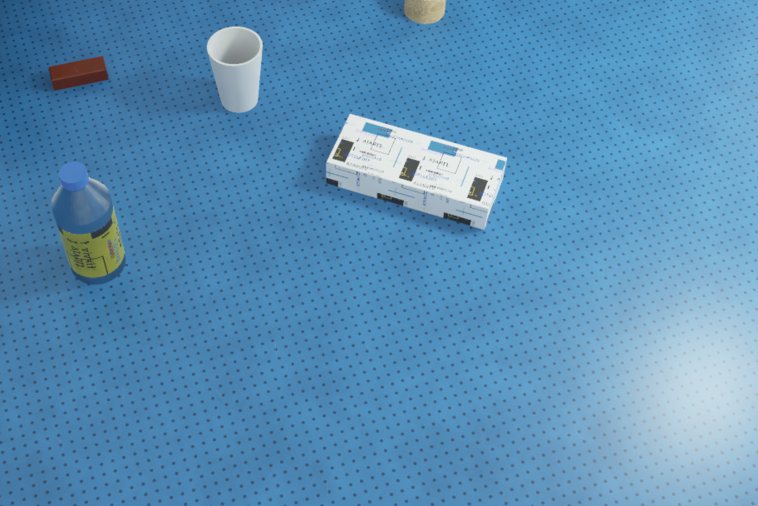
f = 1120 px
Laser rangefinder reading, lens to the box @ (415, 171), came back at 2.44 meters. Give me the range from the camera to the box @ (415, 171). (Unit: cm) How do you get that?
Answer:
Distance from the camera ~ 244.0 cm (your figure)
There's nothing to calculate: the depth is 244.0 cm.
